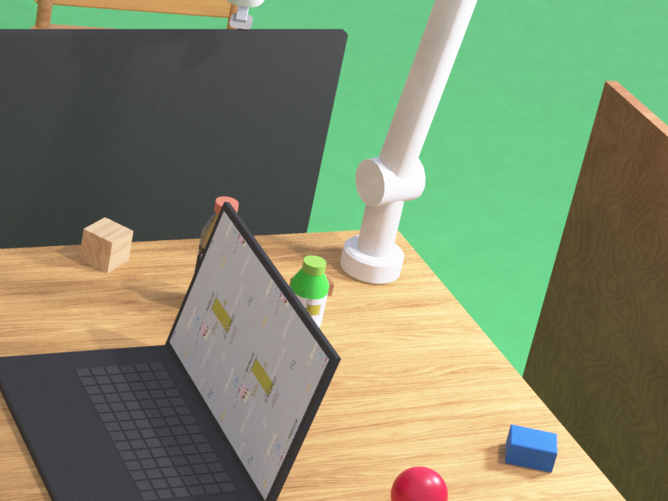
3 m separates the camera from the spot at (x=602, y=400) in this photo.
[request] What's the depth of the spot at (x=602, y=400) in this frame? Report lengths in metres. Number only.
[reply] 3
